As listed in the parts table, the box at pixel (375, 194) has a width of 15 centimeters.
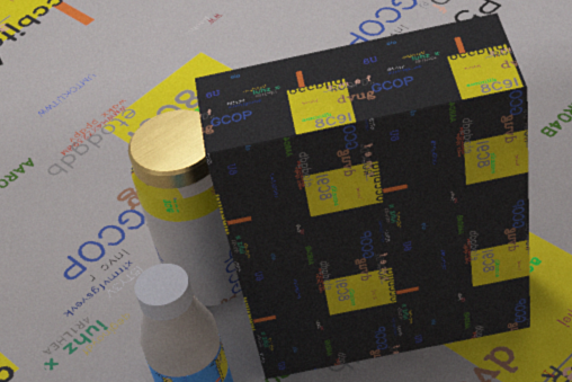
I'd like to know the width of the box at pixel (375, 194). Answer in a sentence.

Measured across, the box at pixel (375, 194) comes to 15 centimeters.

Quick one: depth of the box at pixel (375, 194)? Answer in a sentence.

The box at pixel (375, 194) is at a depth of 63 centimeters.

